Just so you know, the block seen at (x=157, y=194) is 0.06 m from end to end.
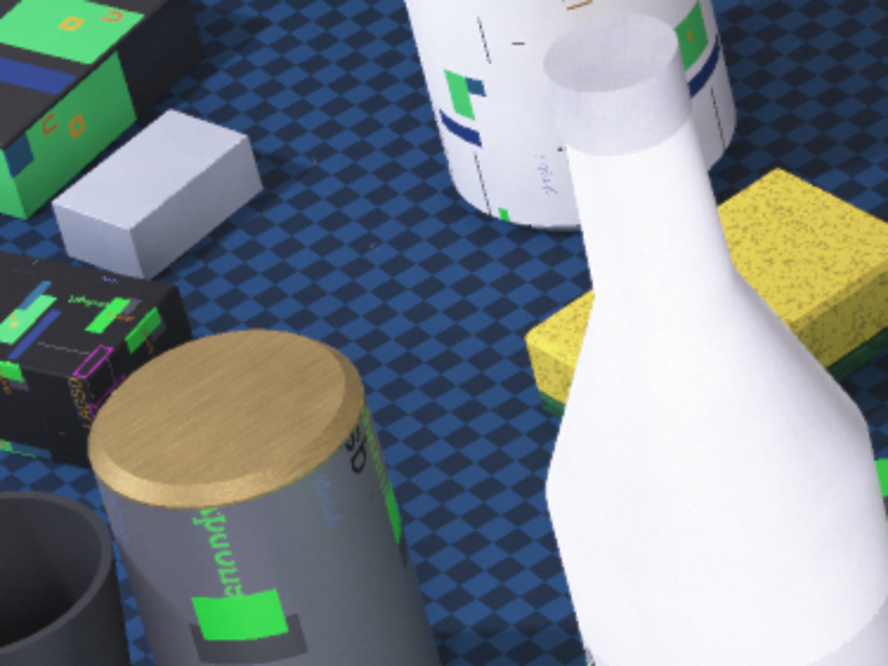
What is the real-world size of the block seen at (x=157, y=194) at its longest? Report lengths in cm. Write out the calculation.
Real size = 6.0 cm (your figure)
Answer: 6.0 cm
